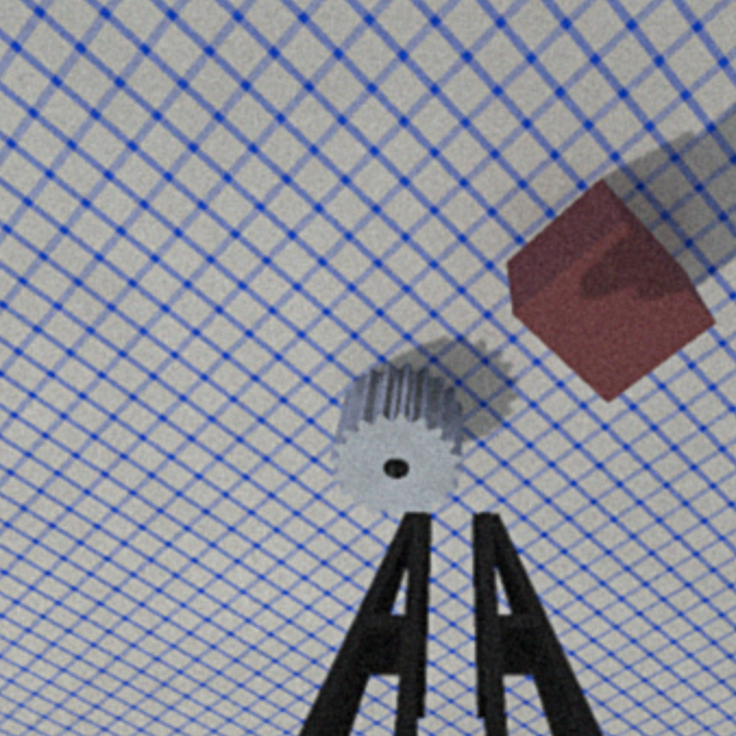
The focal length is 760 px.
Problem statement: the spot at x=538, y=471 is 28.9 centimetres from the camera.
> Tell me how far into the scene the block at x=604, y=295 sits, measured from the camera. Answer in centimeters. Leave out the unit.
20.8
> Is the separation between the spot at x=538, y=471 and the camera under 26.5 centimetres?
No.
